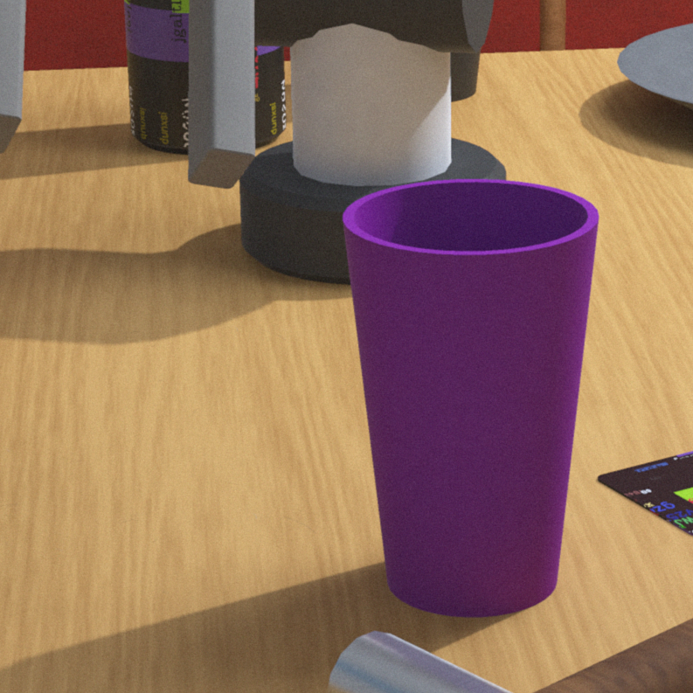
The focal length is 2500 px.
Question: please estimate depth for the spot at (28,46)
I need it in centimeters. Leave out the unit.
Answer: 322.8

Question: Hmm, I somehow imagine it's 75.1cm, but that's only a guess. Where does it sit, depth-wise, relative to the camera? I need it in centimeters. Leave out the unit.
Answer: 322.8

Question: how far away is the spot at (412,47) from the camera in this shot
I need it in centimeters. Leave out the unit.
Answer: 97.4

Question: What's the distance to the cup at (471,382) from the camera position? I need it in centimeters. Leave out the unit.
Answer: 67.4

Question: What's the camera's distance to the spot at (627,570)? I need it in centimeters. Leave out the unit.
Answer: 73.3

